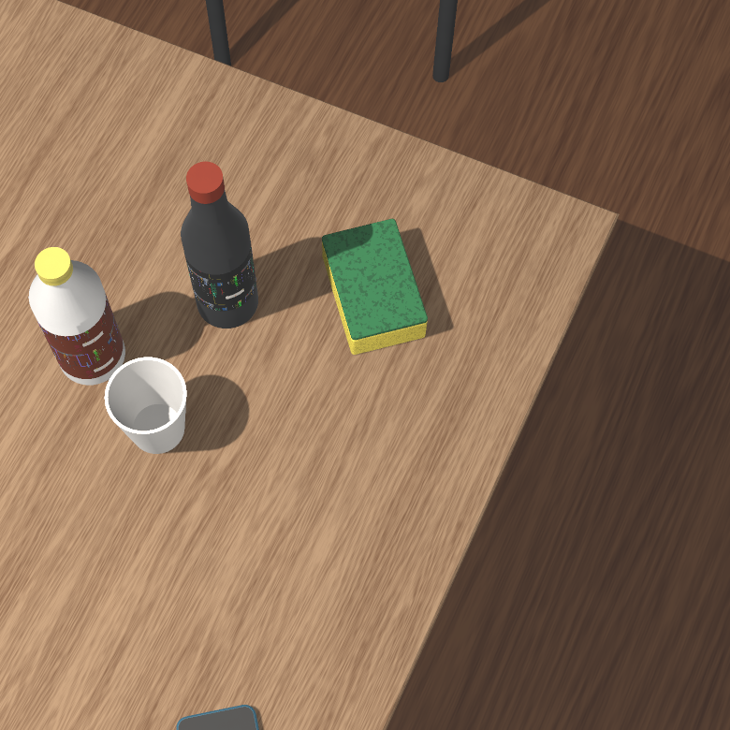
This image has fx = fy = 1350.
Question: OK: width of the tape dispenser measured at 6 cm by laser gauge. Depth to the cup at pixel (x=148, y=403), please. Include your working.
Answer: Actual size ≈ 8.1 cm
Opposite edges: (118, 368), (183, 433)
Size in the image = sqrt((183 - 118)^2 + (433 - 368)^2) = 92 px
Distance = focal length * actual size / size in the image = 1350 * 8.1 / 92 = 118.9 cm
